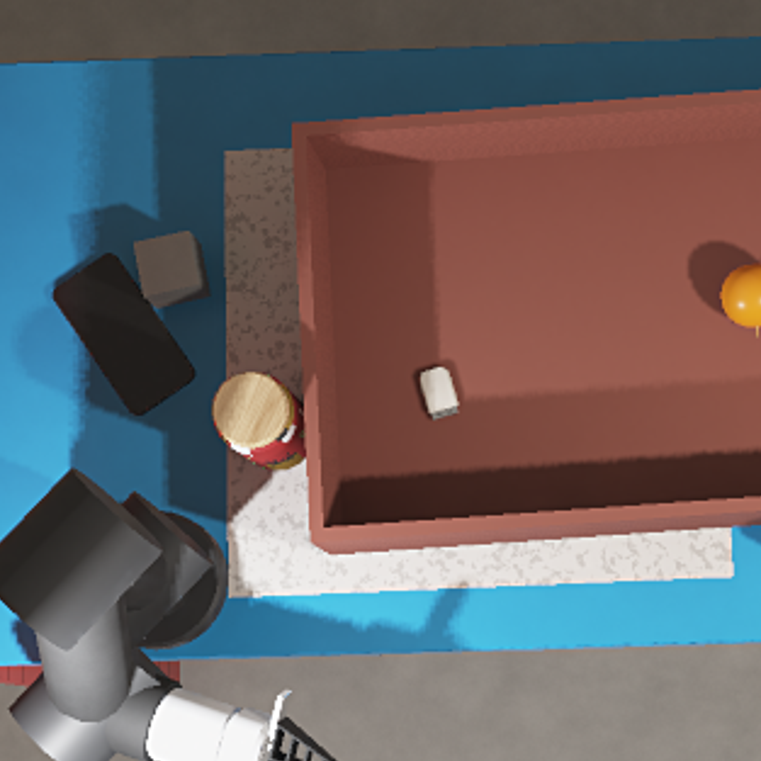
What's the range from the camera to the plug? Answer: 2.15 m
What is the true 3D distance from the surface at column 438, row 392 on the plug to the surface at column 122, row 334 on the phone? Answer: 0.32 m
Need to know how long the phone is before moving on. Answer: 0.15 m
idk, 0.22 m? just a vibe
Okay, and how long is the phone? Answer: 0.15 m
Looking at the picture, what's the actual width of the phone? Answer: 0.07 m
